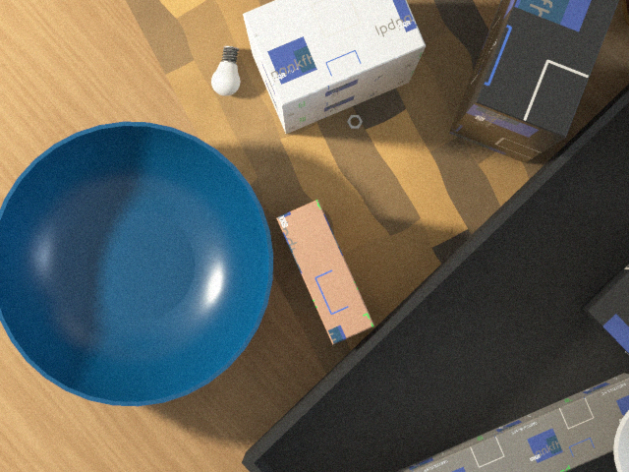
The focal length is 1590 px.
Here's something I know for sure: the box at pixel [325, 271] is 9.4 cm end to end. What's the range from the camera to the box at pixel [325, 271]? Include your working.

Physical size ≈ 9.4 cm (from the question)
Edges: (297, 208), (353, 335)
Apparent size = √((353 − 297)² + (335 − 208)²) = 139 px
Depth = focal length × physical size / apparent size = 1590 × 9.4 / 139 = 107.5 cm
